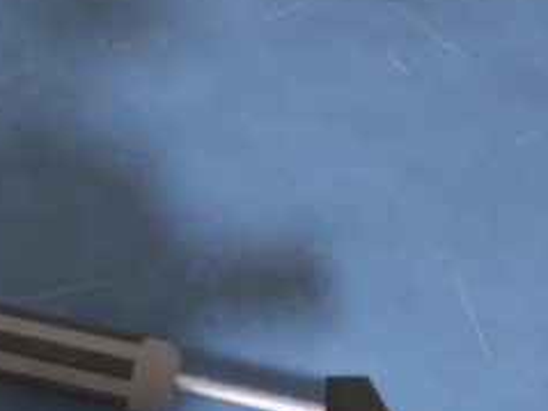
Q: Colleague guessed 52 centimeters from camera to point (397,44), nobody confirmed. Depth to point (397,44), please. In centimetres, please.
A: 30.5
